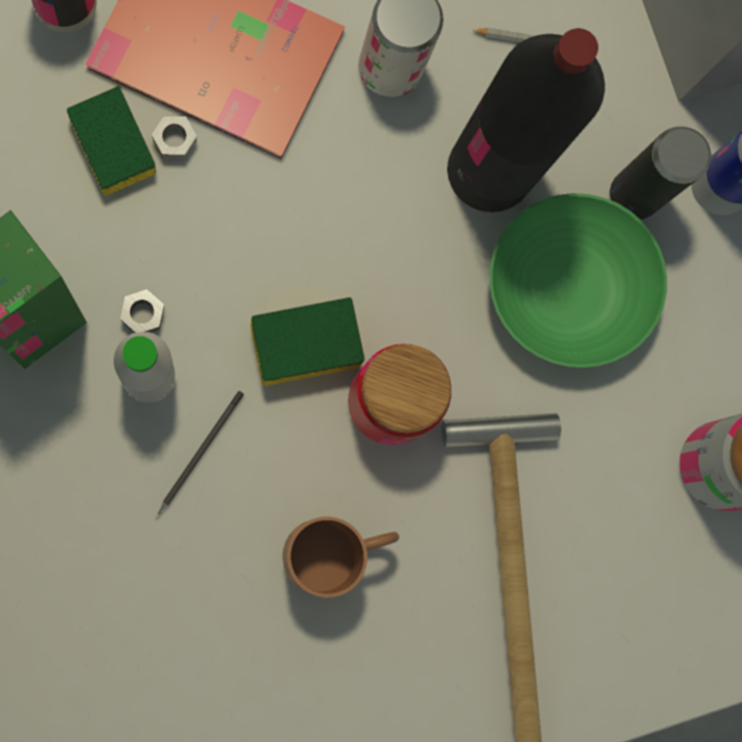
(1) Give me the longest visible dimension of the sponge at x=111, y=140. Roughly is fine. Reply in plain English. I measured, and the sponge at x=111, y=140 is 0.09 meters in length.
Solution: It's 0.09 meters long.
